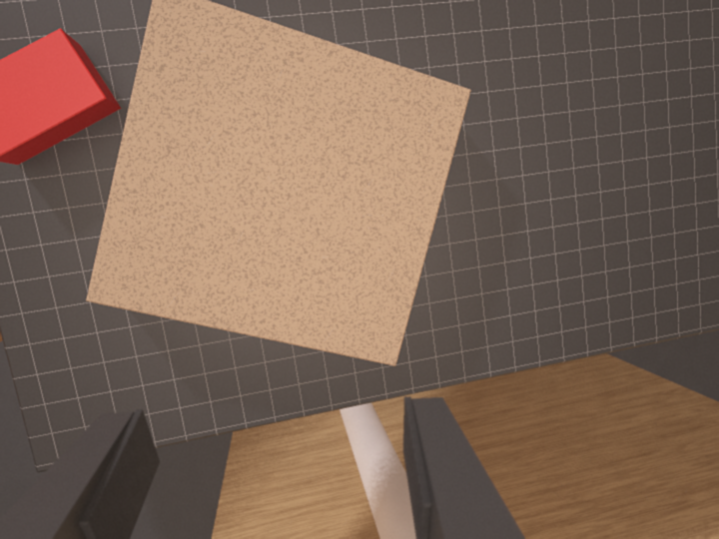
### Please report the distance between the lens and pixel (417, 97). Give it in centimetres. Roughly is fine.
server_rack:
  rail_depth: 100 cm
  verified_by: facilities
Around 27 cm

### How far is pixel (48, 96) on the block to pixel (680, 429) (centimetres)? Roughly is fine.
Around 106 cm

